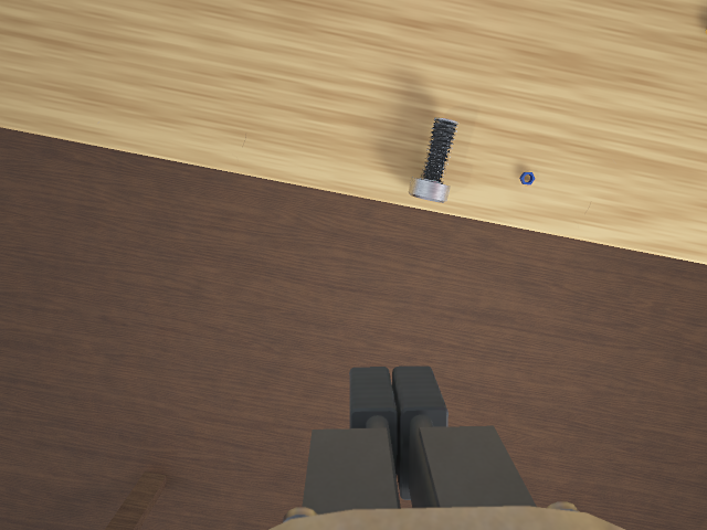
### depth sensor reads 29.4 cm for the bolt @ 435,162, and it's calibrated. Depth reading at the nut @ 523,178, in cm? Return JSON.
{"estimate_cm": 31}

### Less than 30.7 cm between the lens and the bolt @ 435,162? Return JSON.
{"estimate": true}

